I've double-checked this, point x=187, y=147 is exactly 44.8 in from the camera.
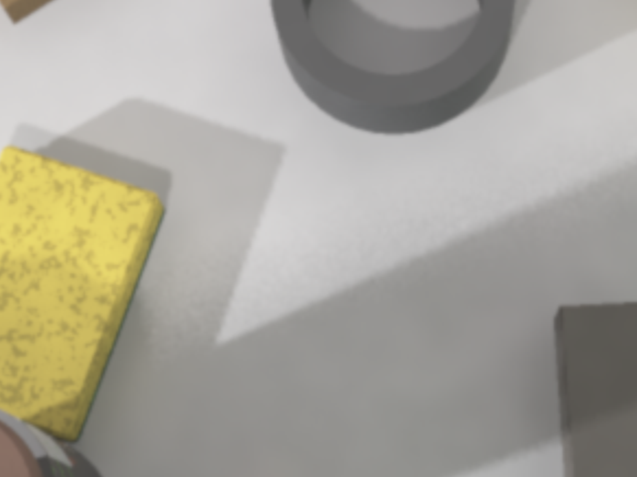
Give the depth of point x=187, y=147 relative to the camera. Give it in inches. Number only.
44.8

